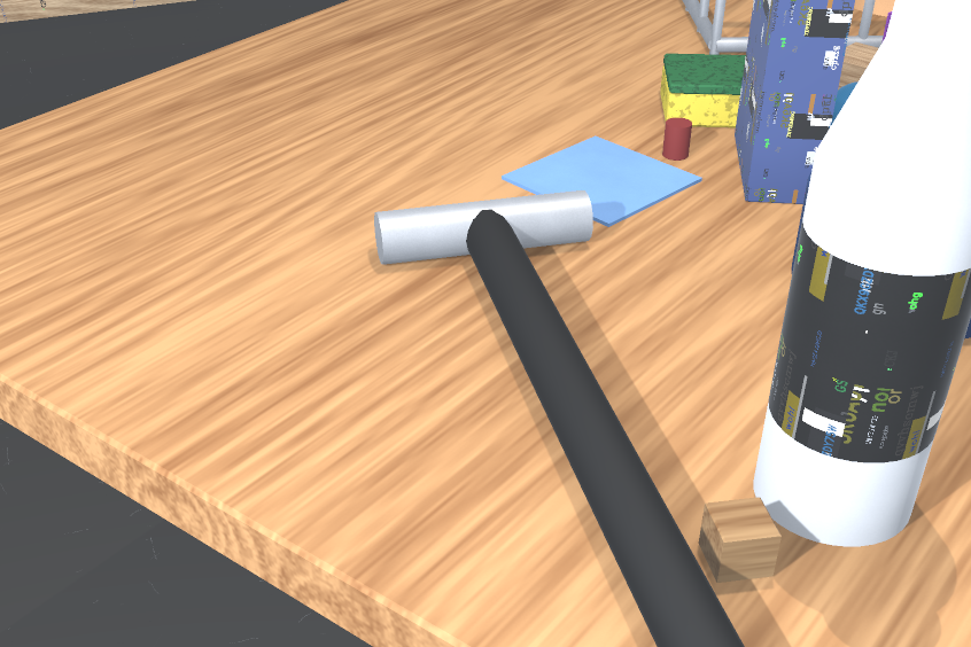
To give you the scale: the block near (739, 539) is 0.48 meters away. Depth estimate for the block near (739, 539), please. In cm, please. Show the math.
Distance = 48.0 cm, as given
No estimate is needed, so the answer is 48.0 cm.
